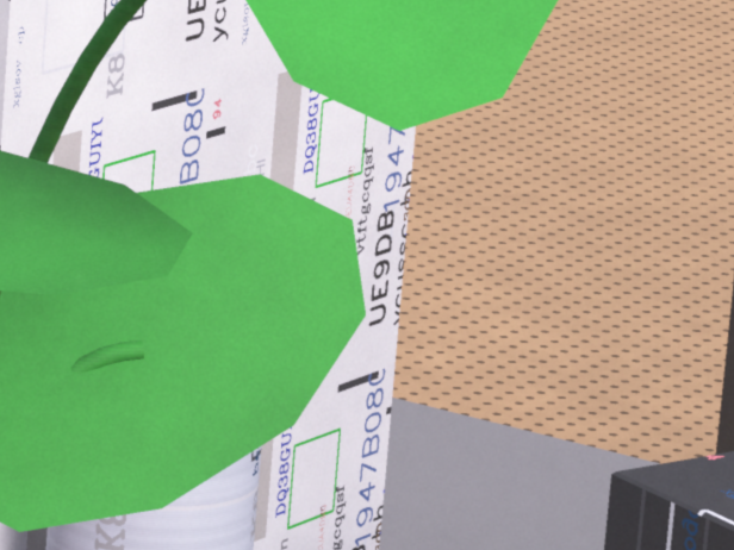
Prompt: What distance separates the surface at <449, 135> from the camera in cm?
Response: Its depth is about 489.3 cm.

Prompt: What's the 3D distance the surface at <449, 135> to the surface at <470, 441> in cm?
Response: I'd say 292.7 cm.

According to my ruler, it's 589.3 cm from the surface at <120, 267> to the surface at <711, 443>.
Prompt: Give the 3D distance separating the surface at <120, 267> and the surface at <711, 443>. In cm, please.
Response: Straight line: 589.3 cm.

